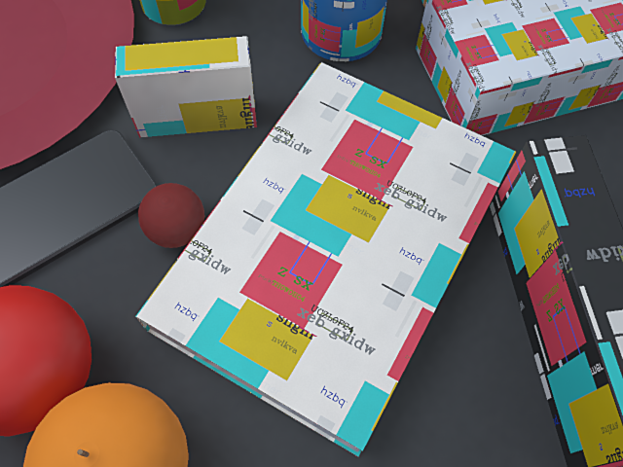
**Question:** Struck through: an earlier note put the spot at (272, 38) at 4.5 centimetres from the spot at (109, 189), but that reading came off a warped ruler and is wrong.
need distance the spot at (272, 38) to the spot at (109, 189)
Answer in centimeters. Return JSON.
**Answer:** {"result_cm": 18.2}

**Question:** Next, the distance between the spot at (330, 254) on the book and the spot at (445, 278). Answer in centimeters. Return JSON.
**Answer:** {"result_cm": 7.3}

